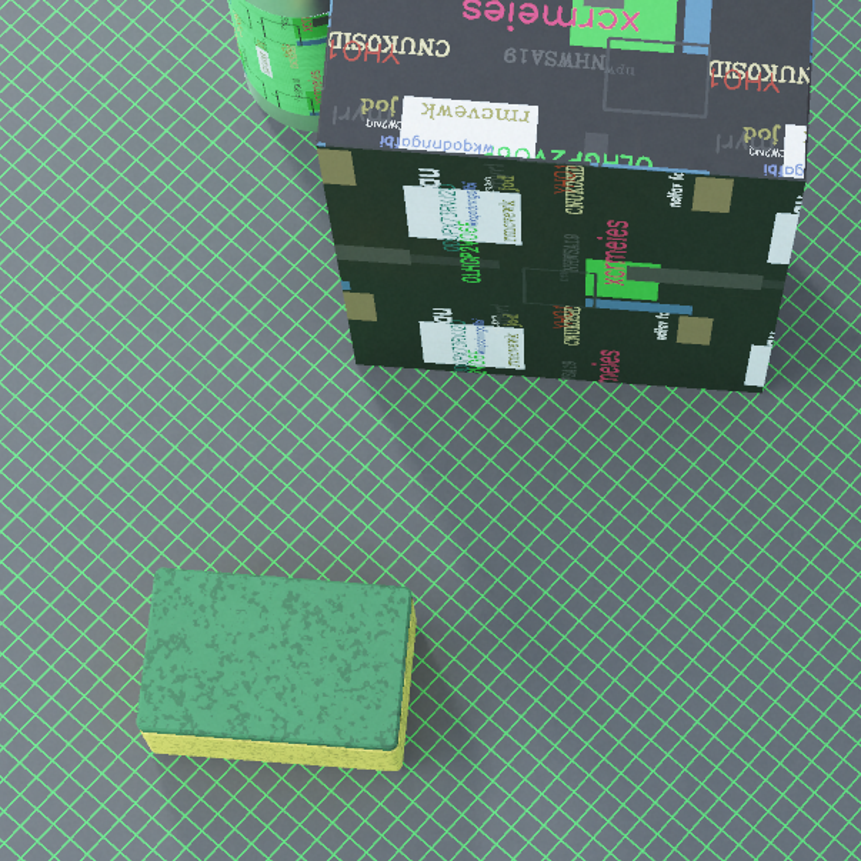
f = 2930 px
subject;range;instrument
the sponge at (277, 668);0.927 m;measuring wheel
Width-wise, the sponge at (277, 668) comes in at 0.059 m.
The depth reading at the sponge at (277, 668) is 0.927 m.
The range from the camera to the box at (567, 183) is 0.839 m.
